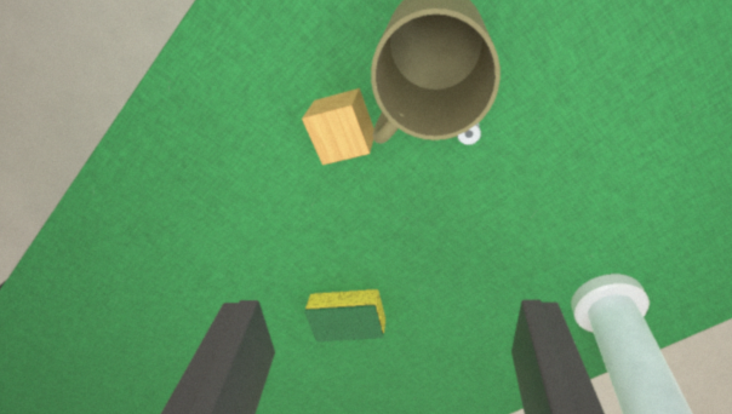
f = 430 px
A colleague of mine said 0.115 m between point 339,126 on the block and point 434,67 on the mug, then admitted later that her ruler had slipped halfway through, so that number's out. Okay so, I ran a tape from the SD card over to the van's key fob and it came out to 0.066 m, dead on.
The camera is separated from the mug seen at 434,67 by 0.388 m.
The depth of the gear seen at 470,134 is 0.406 m.
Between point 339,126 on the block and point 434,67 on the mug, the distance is 0.101 m.
